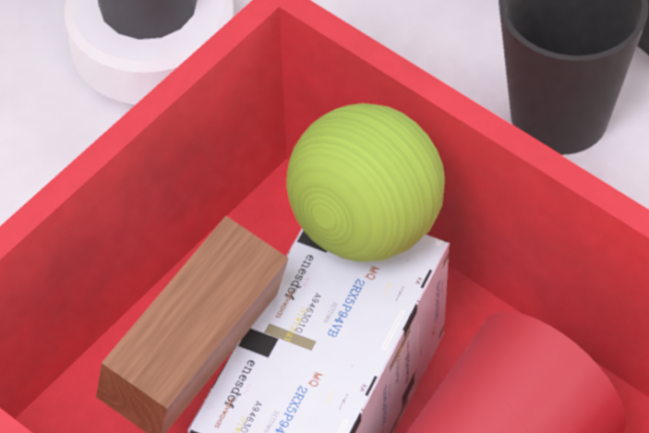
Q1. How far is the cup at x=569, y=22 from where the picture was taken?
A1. 105.9cm.

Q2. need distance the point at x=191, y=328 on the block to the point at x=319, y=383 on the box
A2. 6.5cm.

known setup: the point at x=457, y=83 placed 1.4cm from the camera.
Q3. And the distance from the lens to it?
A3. Roughly 109.2cm. The 1.4cm figure must have the wrong number or unit.

